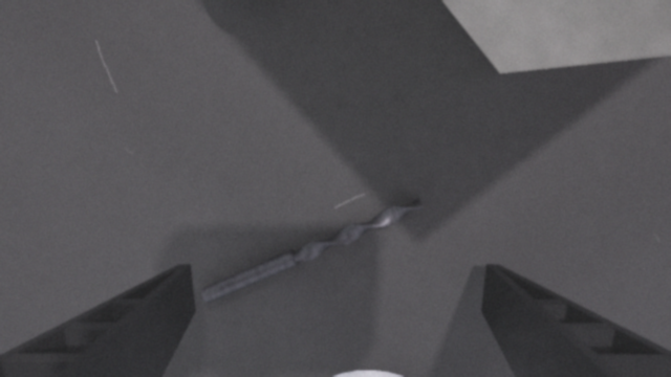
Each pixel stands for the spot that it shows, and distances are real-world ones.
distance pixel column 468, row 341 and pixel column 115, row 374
9 centimetres
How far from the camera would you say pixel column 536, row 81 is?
9.4 centimetres
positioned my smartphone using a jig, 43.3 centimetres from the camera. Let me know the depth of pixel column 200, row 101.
10.1 centimetres
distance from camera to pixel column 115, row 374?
6.6 centimetres
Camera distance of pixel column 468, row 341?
11.3 centimetres
